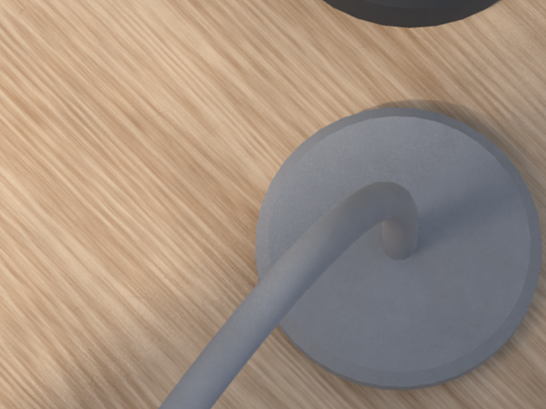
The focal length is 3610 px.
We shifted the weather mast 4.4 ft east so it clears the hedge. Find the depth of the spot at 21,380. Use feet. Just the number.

4.7

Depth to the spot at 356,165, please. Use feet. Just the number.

4.7

